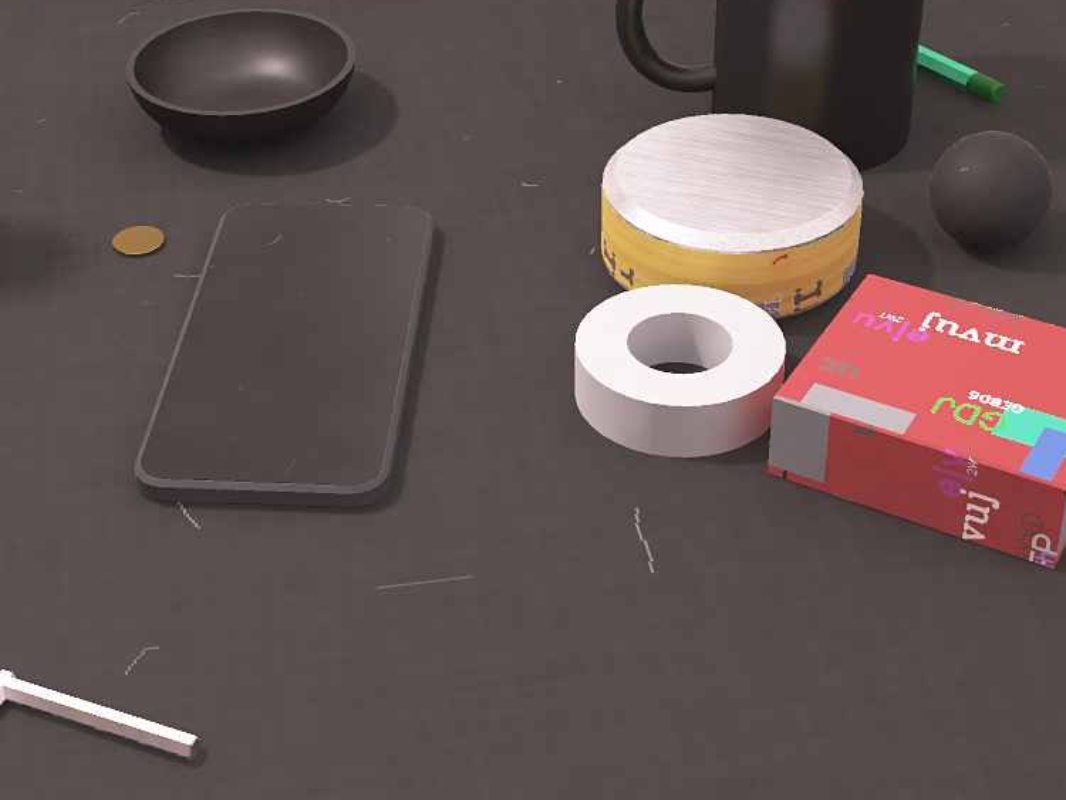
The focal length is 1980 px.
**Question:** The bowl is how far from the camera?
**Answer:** ~78.6 cm

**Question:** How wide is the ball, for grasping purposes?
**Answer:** ~3.9 cm

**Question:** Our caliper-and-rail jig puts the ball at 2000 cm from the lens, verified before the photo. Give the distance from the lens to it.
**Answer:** 2000 cm can't be right. It looks like about 64.4 cm.

